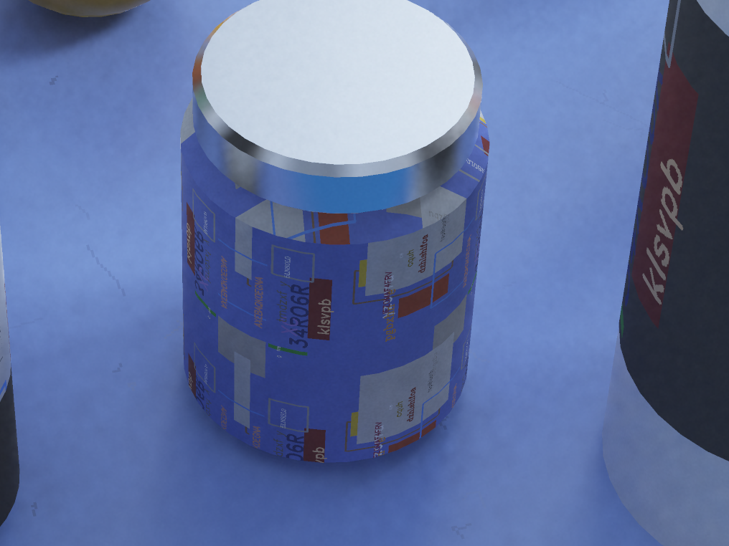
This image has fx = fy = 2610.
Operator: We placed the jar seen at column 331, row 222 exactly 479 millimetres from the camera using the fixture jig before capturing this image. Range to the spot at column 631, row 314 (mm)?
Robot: That's 498 millimetres.
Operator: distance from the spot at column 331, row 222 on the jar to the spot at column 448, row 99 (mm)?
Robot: I get 32 millimetres.
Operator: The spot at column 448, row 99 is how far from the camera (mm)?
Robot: It's 484 millimetres away.
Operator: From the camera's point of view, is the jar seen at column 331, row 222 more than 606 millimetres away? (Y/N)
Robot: N
